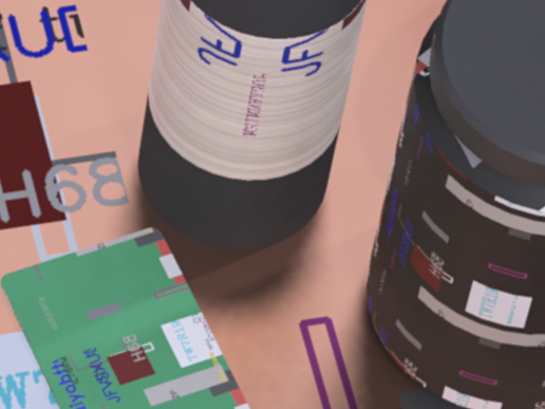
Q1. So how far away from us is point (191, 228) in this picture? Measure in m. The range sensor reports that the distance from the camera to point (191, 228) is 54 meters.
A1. I think there's been a mix-up: it looks like 1.57 meters, not 54 meters.

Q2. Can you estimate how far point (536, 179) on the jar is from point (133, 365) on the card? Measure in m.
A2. That's roughly 0.17 meters.

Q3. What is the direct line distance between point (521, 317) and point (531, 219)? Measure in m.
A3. The distance is about 0.05 meters.

